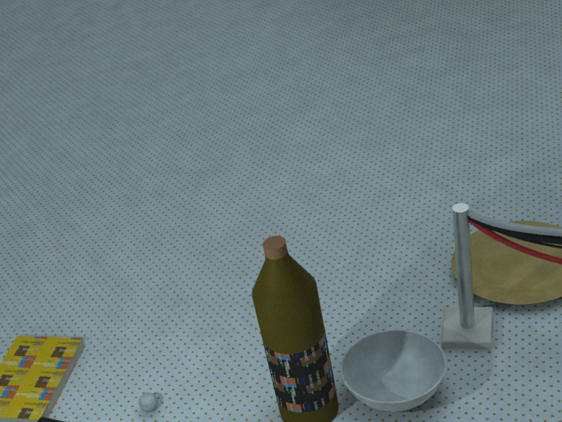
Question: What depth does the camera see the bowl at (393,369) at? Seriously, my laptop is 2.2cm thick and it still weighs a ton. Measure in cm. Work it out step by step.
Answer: Actual size ≈ 15.1 cm
Edges: (340, 370), (445, 370)
Size in pixels = 445 - 340 = 105 px
Focal length ≈ 940 px
Distance = focal length × actual size / size in pixels = 940 × 15.1 / 105 = 135.2 cm
